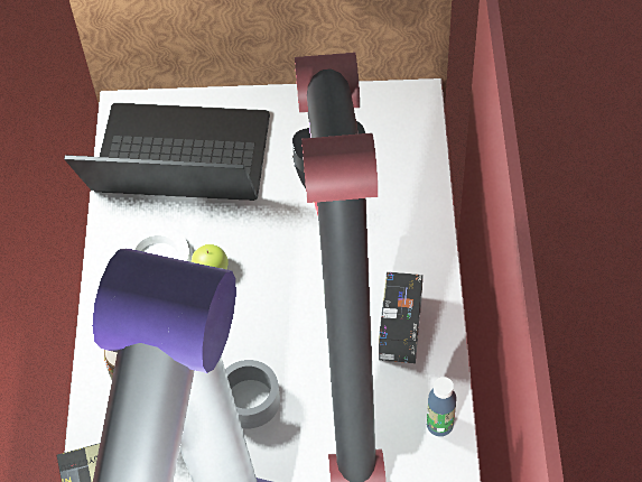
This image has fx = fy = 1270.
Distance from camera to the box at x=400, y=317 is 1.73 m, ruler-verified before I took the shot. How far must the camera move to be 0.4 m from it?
It works out to 1.33 m.
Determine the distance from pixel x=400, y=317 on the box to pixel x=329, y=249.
Straight line: 0.52 m.
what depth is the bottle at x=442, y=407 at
1.63 m from the camera.
